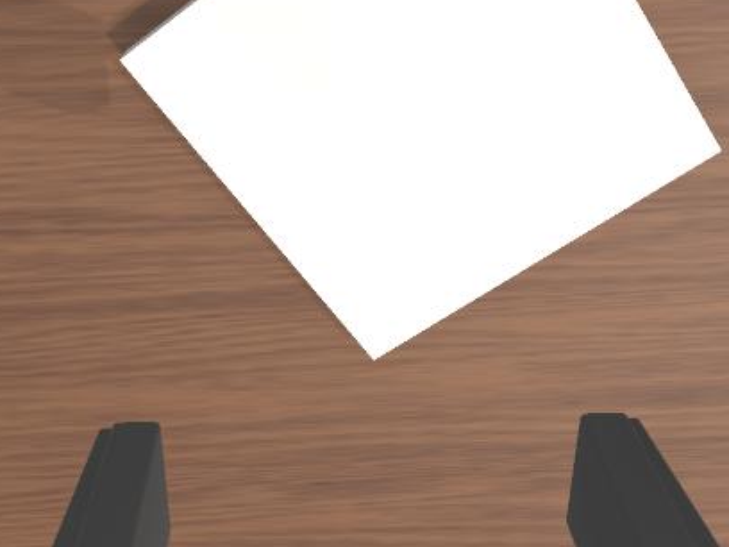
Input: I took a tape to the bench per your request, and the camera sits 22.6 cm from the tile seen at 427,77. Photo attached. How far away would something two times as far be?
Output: 45.2 cm.
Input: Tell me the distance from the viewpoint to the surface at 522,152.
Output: 23.7 cm.
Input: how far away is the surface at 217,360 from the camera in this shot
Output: 27.4 cm.
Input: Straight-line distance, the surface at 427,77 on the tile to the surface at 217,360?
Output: 10.7 cm.
